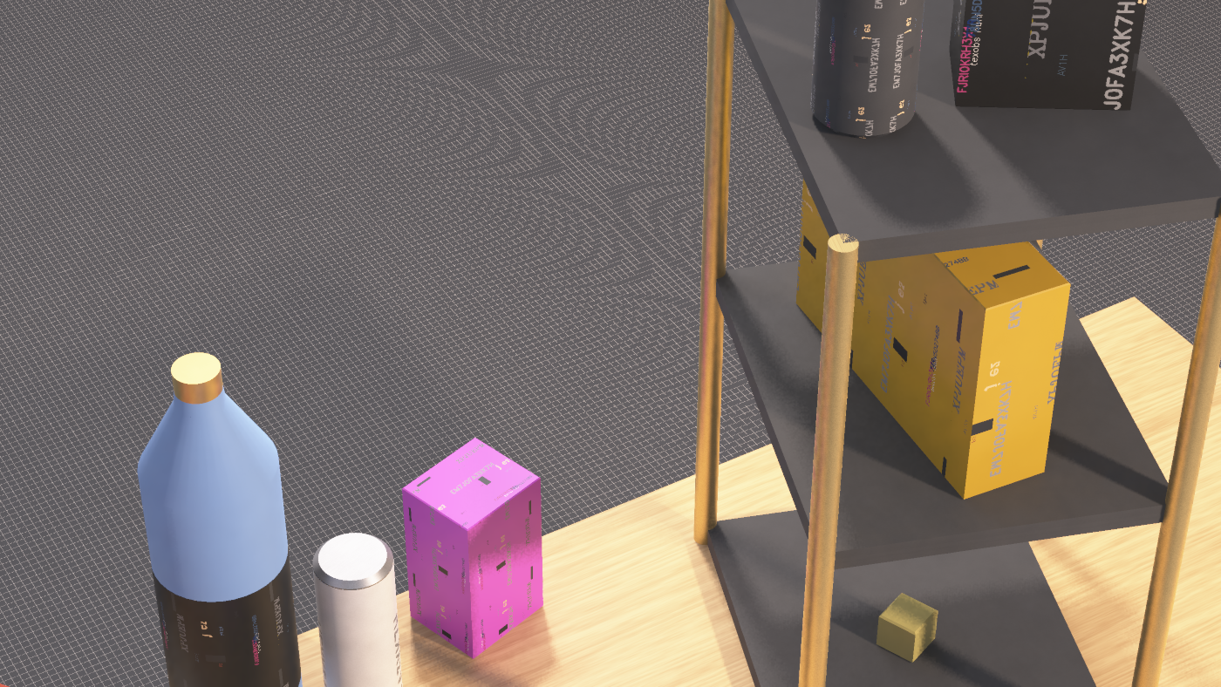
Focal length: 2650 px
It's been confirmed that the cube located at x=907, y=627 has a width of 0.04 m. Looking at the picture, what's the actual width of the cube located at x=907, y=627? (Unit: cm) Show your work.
Physical size ≈ 4.0 cm (given)
No estimate is needed, so the answer is 4.0 cm.
